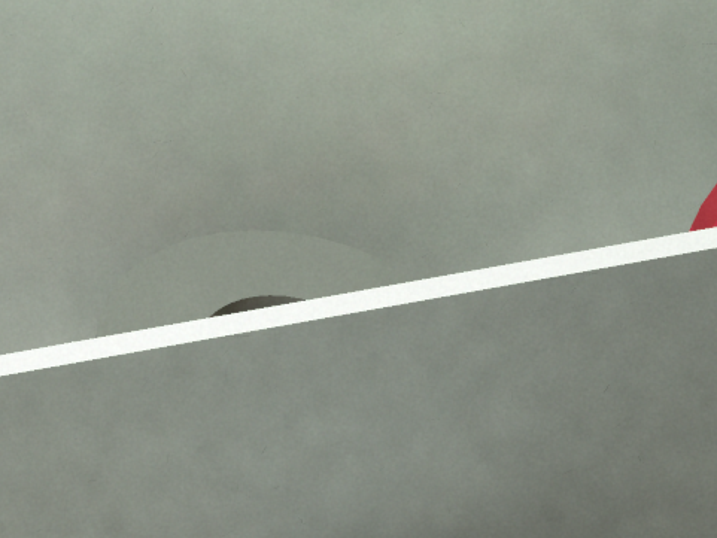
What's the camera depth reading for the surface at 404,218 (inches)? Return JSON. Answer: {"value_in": 41.6}
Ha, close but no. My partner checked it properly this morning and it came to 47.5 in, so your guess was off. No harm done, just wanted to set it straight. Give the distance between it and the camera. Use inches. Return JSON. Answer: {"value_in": 47.5}
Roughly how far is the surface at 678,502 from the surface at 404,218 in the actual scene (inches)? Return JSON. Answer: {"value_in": 9.6}
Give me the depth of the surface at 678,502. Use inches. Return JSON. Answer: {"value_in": 38.3}
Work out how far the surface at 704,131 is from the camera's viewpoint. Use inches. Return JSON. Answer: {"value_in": 47.4}
